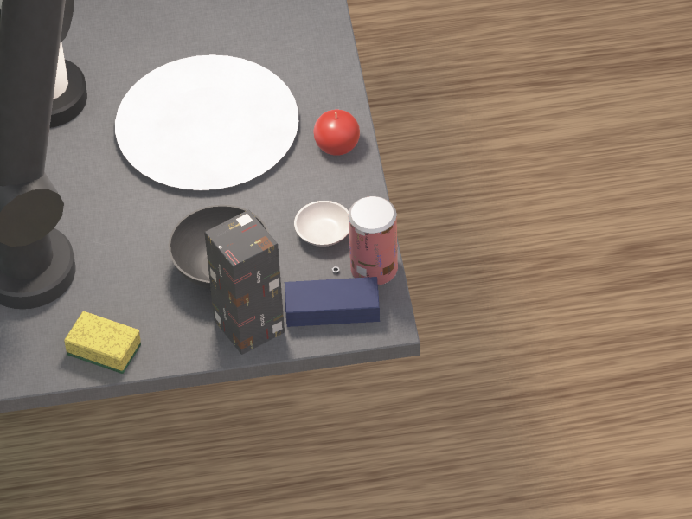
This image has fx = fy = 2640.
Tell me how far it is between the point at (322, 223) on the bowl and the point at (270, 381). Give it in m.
0.7 m

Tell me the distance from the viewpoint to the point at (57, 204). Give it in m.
3.56 m

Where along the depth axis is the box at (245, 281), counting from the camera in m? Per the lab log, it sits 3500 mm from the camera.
3.5 m

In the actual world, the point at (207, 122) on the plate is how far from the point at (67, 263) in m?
0.35 m

